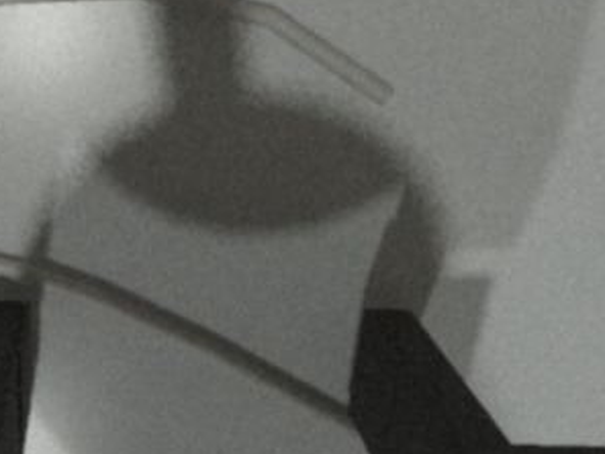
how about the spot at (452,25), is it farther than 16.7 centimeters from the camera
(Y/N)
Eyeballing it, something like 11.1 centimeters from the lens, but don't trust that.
N
